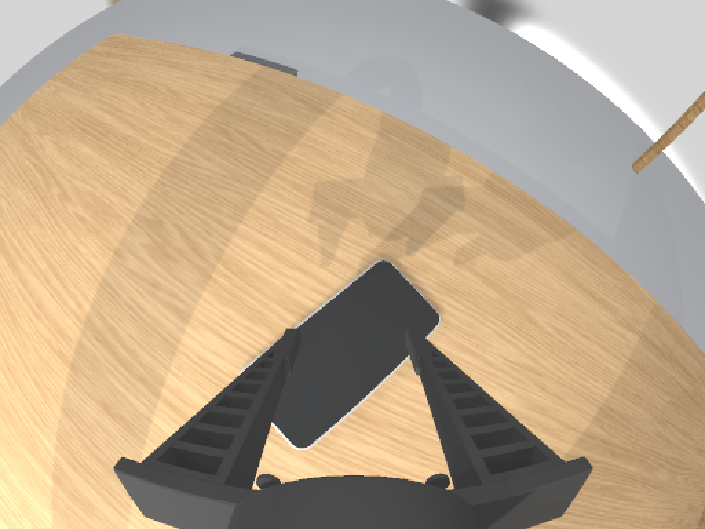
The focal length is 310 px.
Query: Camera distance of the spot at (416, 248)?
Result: 27.8 centimetres
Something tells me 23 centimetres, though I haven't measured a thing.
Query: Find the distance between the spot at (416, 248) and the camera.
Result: 27.8 centimetres
